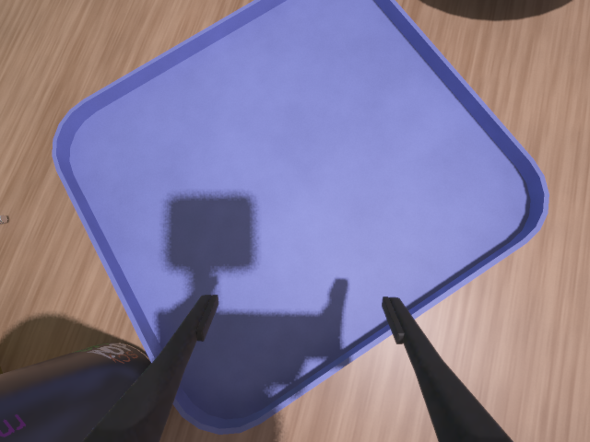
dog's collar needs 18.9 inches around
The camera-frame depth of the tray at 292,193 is 7.4 inches.
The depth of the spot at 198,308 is 4.5 inches.
